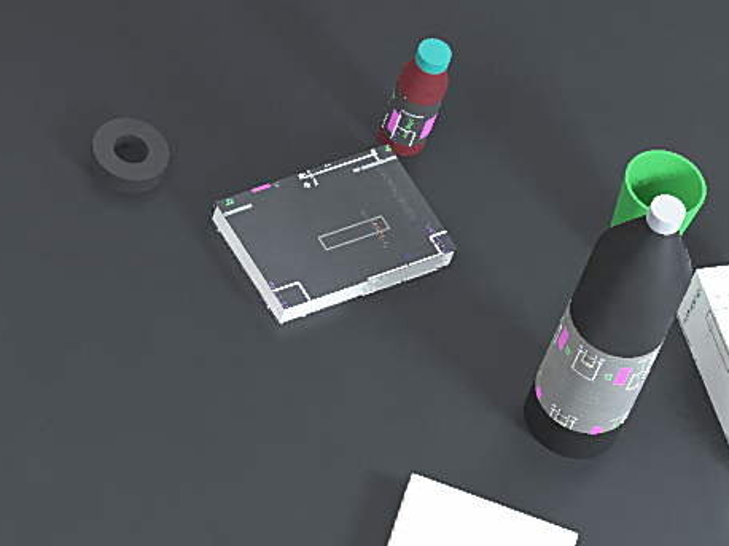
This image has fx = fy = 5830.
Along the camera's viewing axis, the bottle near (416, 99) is 5.21 metres out.
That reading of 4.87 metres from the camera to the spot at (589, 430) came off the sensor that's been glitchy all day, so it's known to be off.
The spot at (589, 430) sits 5.08 metres from the camera.
